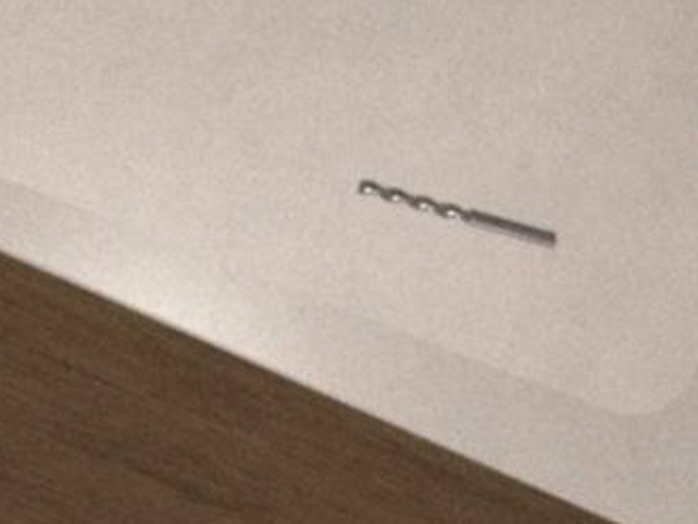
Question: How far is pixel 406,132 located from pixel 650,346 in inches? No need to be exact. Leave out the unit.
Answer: 4

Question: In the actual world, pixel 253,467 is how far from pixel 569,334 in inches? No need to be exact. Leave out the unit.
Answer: 42

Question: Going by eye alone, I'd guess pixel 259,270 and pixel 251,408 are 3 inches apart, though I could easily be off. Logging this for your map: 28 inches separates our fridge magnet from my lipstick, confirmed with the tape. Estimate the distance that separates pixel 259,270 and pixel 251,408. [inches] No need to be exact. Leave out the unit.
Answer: 41

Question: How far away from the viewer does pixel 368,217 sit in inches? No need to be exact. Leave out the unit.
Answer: 12

